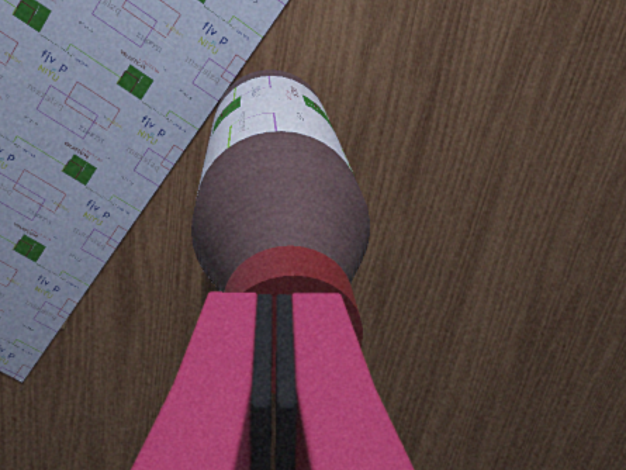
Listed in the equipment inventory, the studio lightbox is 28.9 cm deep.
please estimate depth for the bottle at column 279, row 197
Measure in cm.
roughly 14.7 cm

